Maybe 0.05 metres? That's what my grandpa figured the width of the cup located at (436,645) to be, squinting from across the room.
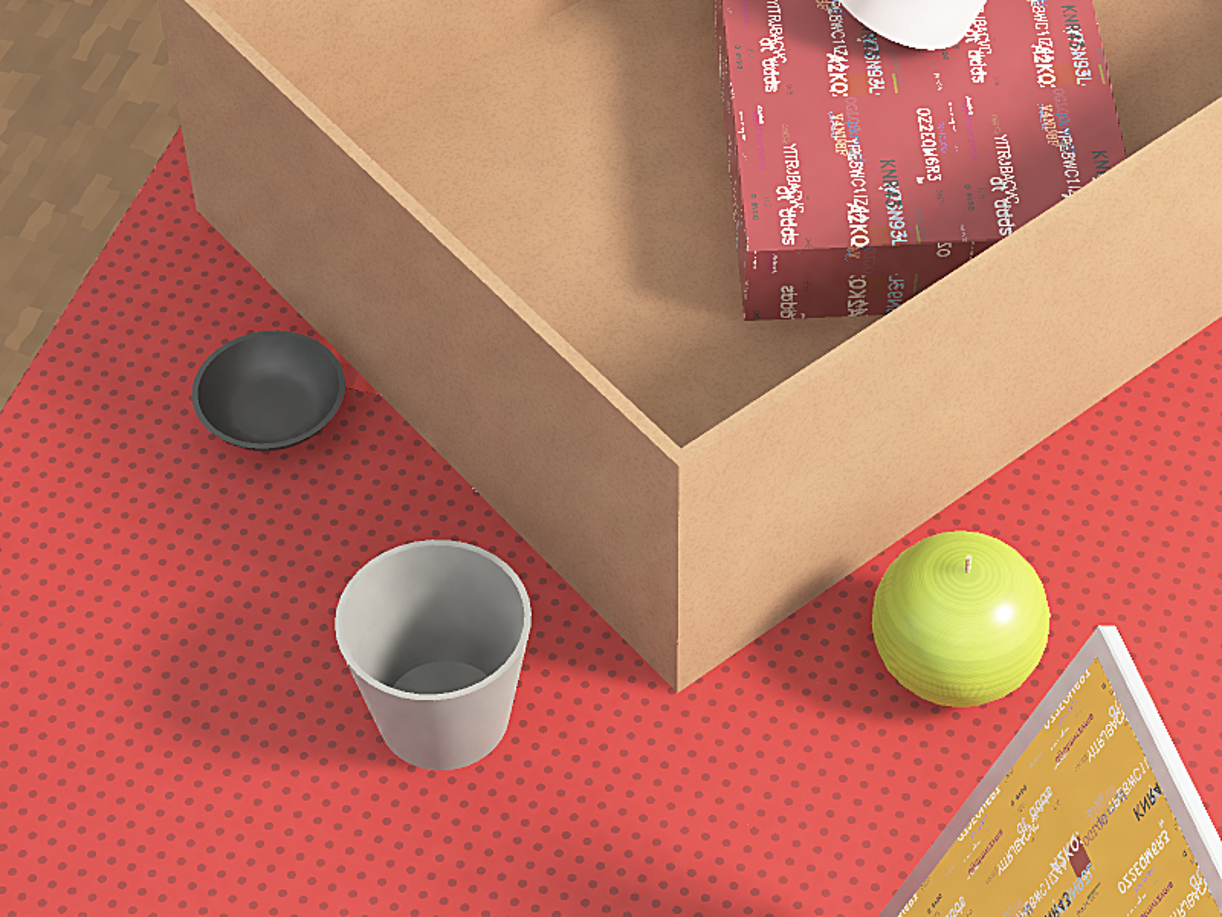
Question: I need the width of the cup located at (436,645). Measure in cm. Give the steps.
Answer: Distance ≈ 125.6 cm
Edge pixels: (361, 690), (529, 609)
Size in the image = sqrt((529 - 361)^2 + (690 - 609)^2) = 187 px
Focal length ≈ 2860 px
Real size = distance * size in the image / focal length = 125.6 * 187 / 2860 = 8.2 cm
